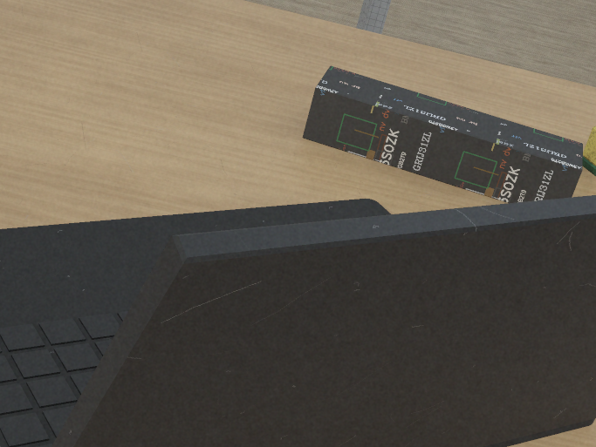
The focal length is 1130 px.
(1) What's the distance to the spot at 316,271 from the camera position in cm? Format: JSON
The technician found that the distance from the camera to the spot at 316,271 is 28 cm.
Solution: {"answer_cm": 28}
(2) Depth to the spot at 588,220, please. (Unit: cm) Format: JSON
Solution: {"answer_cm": 32.2}
